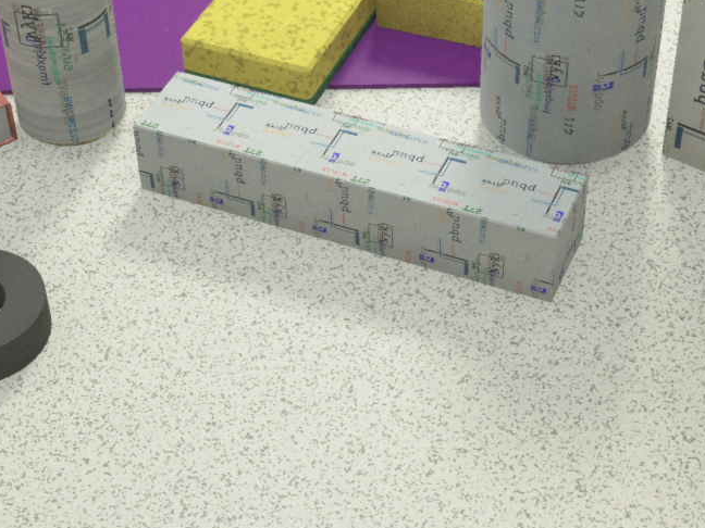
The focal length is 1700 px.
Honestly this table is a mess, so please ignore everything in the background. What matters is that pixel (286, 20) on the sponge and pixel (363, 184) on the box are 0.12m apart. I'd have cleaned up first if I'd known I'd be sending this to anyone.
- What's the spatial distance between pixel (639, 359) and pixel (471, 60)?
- 0.181m.
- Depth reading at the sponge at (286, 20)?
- 0.71m.
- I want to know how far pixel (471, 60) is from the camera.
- 0.724m.
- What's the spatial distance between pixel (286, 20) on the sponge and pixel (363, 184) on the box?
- 0.12m.
